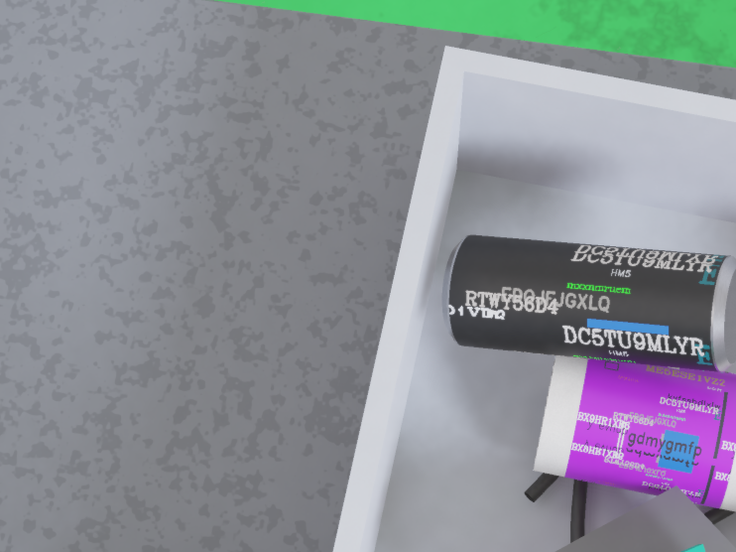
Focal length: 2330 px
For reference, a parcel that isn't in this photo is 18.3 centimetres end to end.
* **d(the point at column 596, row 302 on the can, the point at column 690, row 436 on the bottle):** 8.1 centimetres
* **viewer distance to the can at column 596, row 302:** 106 centimetres
